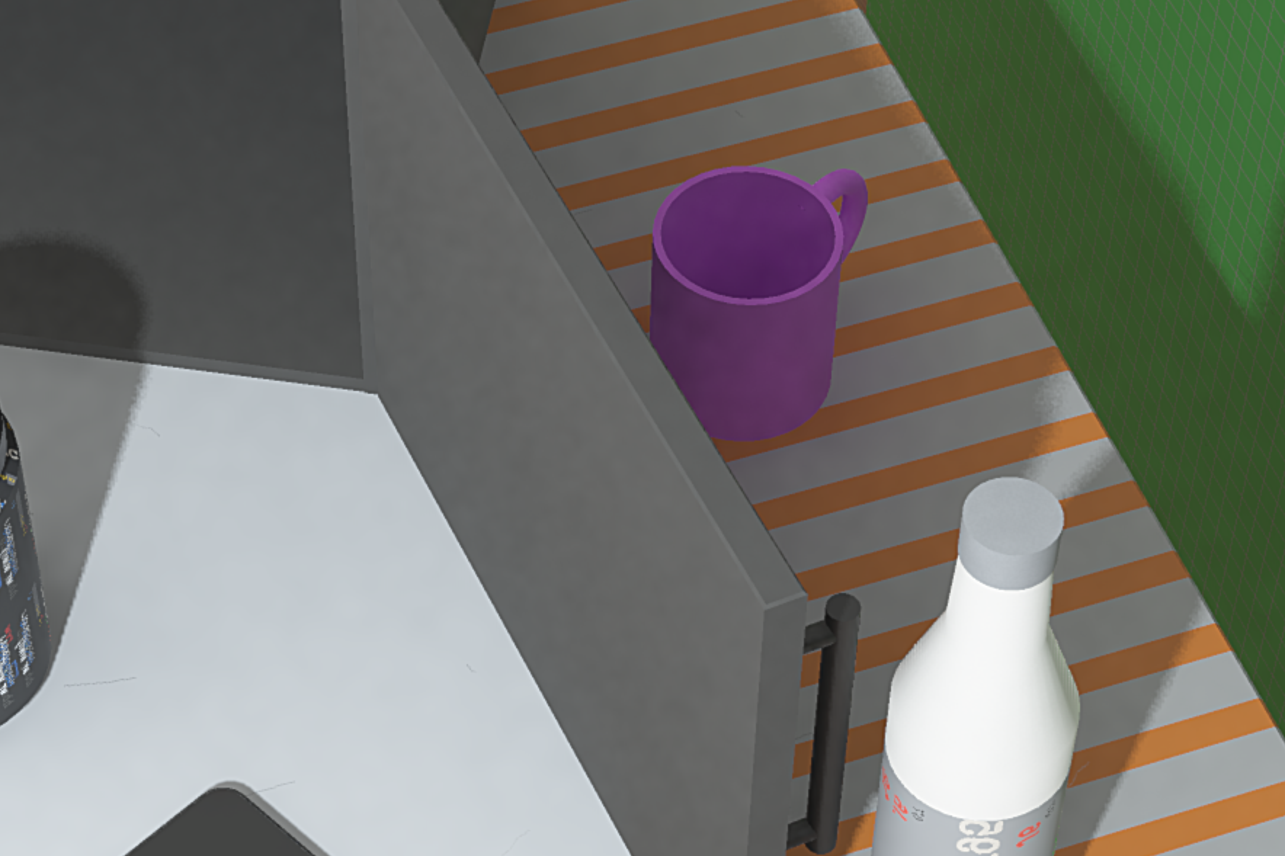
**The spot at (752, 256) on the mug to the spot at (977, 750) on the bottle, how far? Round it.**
roughly 34 cm

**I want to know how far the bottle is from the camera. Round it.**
roughly 114 cm

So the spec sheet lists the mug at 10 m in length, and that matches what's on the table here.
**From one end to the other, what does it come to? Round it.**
I think there's been a mix-up: it looks like 10 cm, not 10 m.

